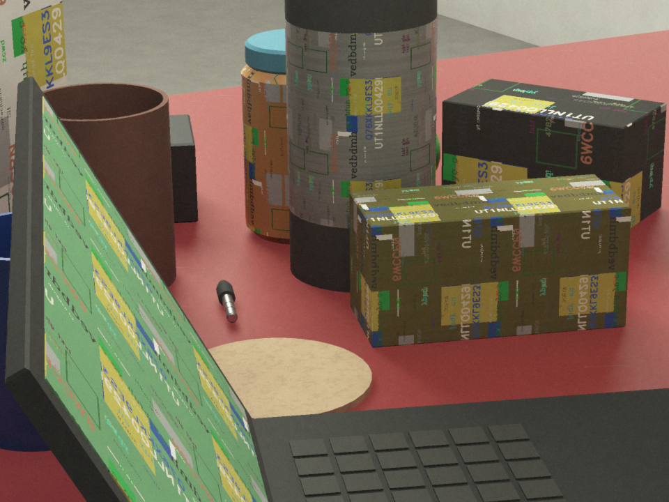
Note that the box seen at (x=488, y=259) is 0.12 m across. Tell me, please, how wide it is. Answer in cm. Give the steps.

Physical size: about 12.0 cm (your figure)
So the width is 12.0 cm.
